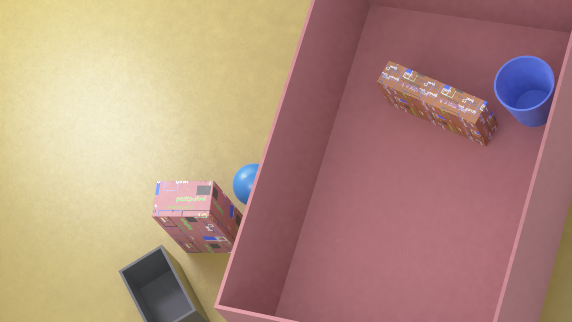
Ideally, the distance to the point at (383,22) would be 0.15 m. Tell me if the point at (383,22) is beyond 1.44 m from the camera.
Yes.
